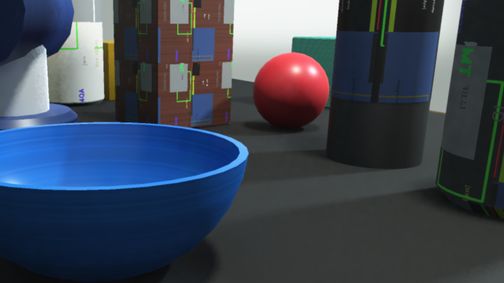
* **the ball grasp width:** 59 millimeters
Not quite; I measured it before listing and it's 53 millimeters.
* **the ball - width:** 53 millimeters
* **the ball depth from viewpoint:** 400 millimeters
